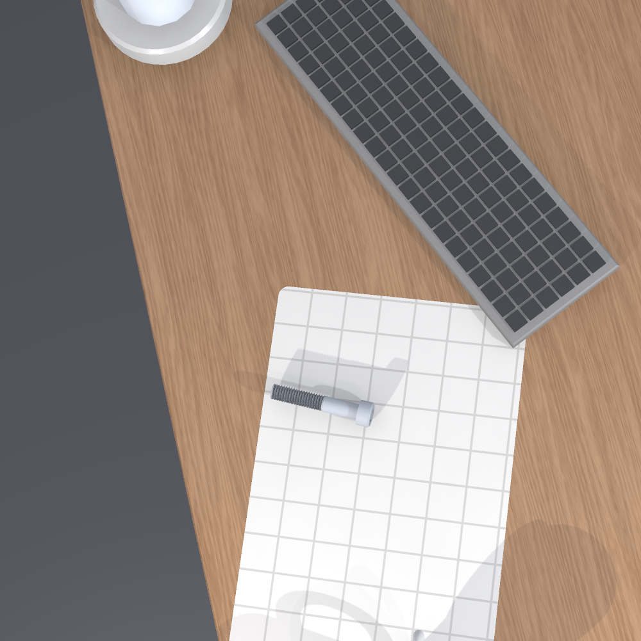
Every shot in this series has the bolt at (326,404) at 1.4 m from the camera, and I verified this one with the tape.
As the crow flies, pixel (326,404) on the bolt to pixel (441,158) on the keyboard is 0.3 m.
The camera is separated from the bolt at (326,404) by 1.4 m.
